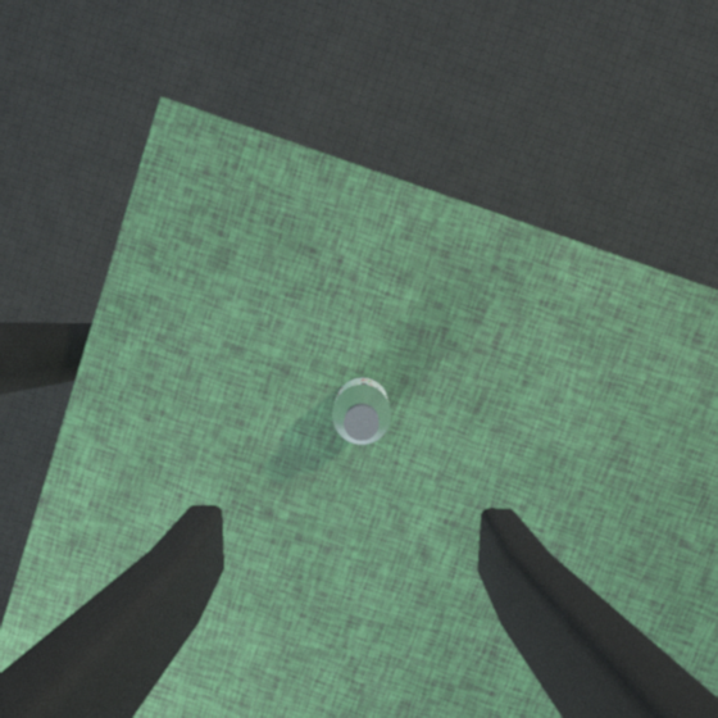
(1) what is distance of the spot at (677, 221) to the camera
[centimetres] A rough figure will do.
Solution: About 129 centimetres.
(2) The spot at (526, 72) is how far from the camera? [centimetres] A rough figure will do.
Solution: About 127 centimetres.
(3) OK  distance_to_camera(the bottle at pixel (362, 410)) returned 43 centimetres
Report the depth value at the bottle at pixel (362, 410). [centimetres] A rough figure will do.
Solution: 43 centimetres.
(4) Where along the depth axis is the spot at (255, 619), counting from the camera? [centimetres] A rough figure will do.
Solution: About 58 centimetres.
